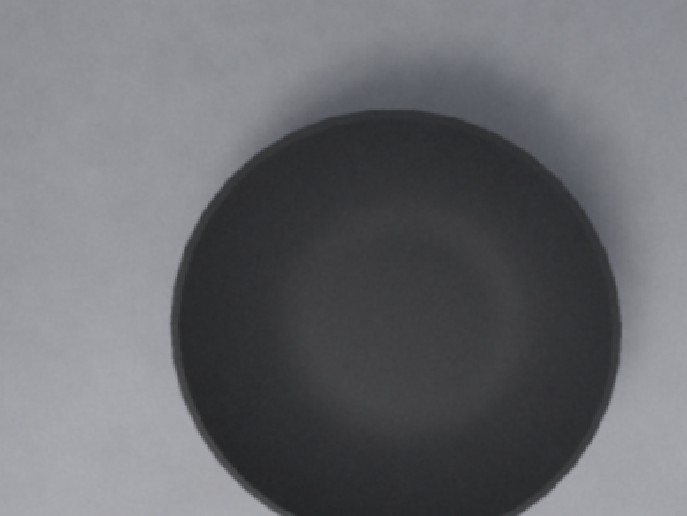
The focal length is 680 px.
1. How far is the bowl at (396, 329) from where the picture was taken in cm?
25.7 cm
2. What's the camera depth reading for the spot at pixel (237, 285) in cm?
25.3 cm
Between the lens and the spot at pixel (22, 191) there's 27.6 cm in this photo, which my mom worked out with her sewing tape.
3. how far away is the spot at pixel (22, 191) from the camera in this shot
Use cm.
27.6 cm
